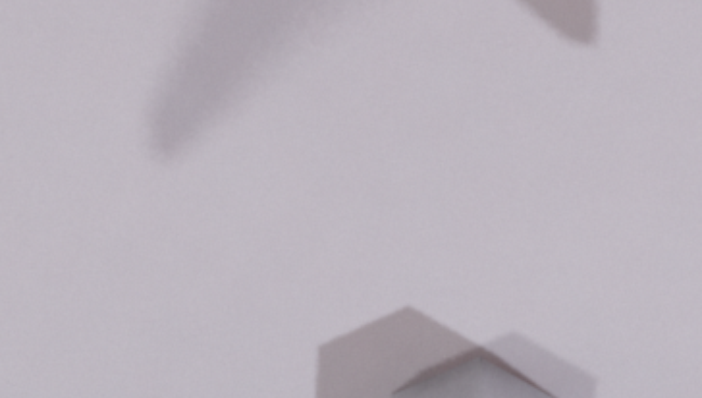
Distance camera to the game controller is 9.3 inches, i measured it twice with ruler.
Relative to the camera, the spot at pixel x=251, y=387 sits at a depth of 6.1 inches.
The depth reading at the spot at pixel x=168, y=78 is 5.4 inches.
